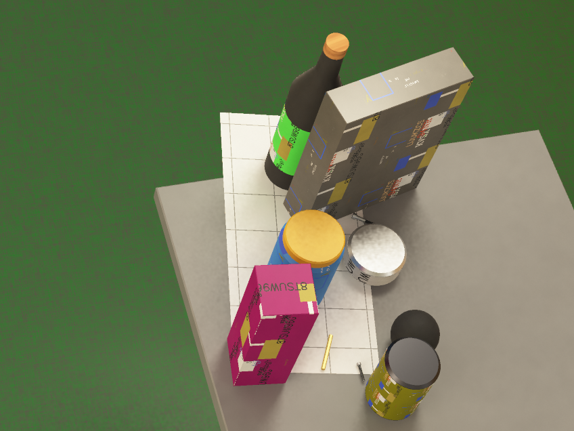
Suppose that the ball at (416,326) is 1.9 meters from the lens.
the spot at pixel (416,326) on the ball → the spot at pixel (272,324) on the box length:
0.26 meters
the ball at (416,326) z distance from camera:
1.9 meters
